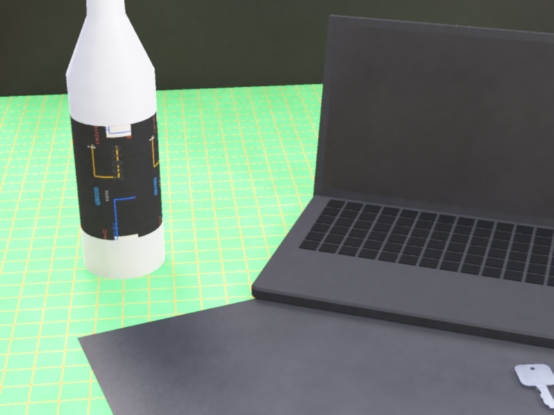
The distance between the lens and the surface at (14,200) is 110 cm.
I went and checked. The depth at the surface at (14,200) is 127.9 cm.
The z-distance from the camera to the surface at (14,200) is 127.9 cm.
